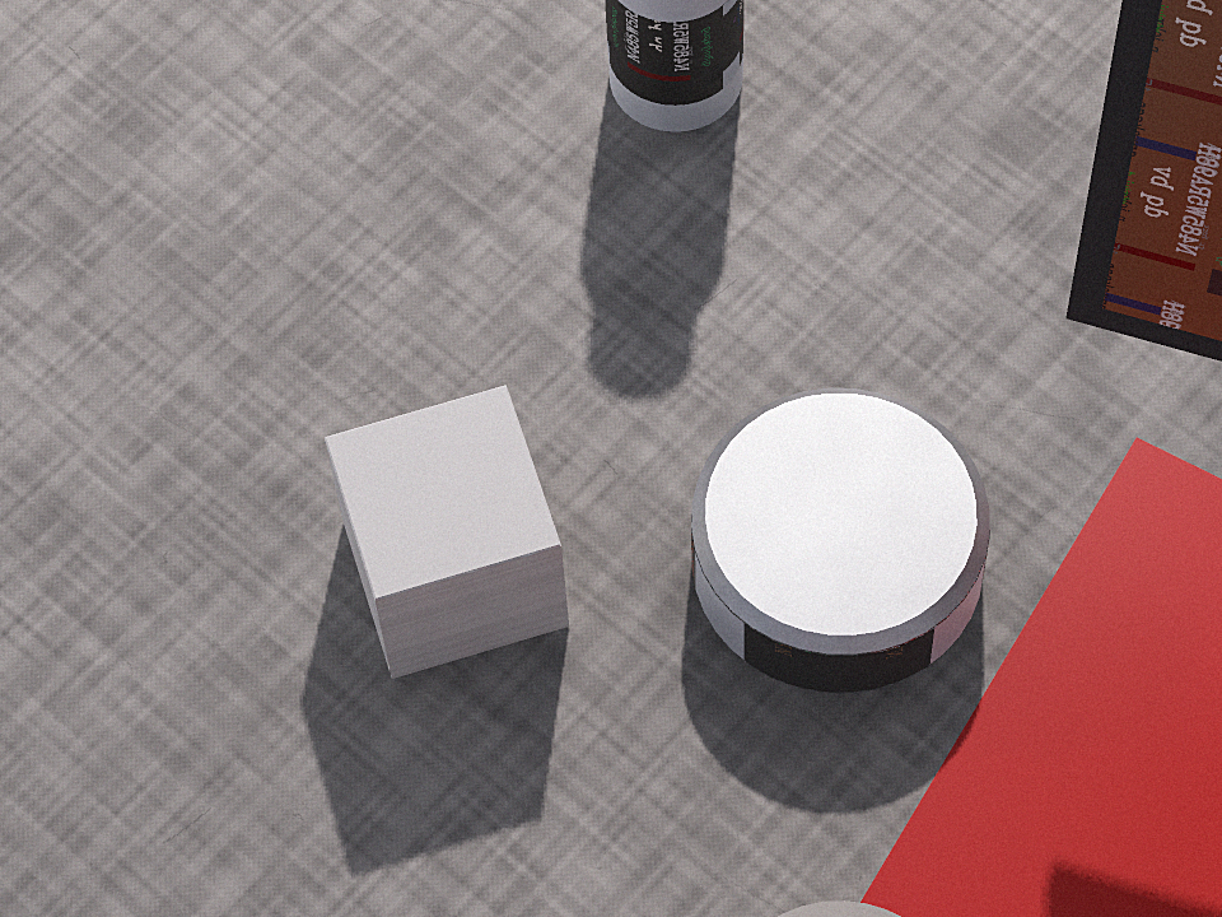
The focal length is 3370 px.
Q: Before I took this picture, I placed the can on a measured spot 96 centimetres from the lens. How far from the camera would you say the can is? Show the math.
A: Depth ≈ 96.0 cm (from the question)
Answer: 96.0 cm
